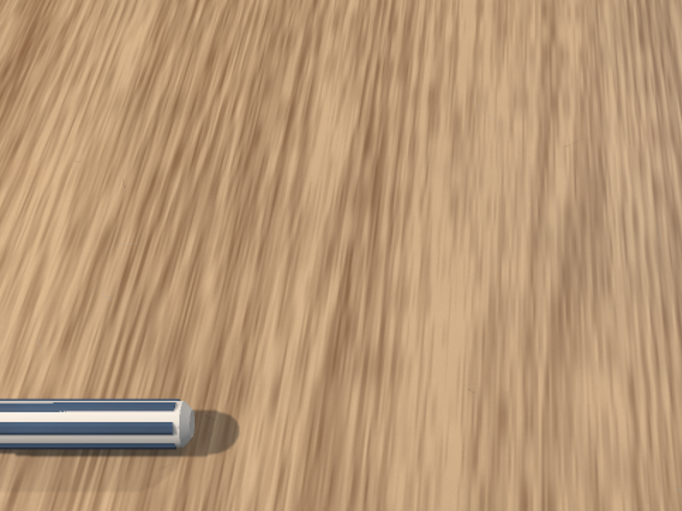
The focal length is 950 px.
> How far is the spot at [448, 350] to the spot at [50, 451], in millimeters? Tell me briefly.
~147 mm
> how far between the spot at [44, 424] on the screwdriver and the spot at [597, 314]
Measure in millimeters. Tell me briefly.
Around 203 mm, point to point.
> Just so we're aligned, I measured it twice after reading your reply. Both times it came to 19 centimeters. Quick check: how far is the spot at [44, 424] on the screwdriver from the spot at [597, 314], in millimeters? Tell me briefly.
Straight line: 190 mm.
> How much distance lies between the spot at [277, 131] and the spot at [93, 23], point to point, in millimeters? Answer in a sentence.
I get 113 mm.
